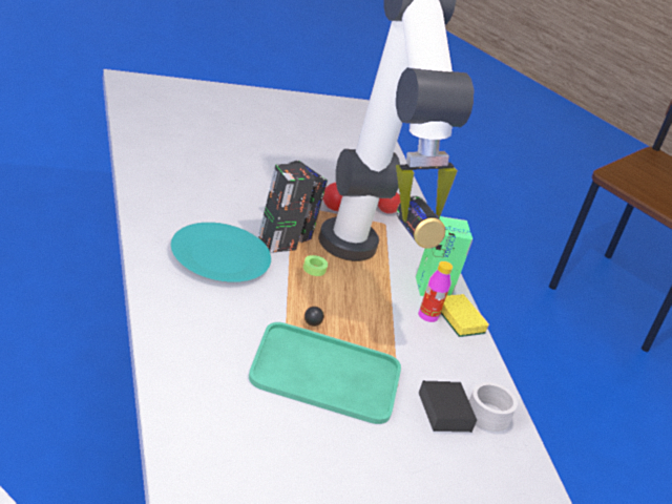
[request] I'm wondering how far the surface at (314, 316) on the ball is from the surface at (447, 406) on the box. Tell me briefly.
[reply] Roughly 0.3 metres.
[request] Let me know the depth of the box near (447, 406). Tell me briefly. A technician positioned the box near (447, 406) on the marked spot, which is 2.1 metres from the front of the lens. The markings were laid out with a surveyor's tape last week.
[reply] It's 2.1 metres away.
